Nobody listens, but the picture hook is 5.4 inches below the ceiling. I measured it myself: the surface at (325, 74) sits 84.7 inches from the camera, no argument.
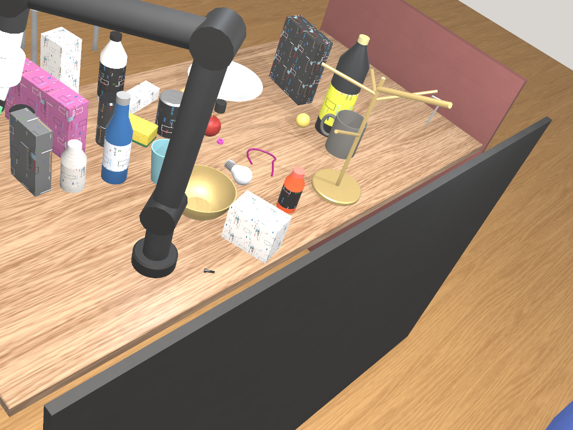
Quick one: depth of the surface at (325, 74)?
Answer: 84.7 inches
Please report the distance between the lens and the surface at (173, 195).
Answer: 46.7 inches
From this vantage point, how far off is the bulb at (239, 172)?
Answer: 62.1 inches
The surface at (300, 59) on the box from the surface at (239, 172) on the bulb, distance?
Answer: 20 inches
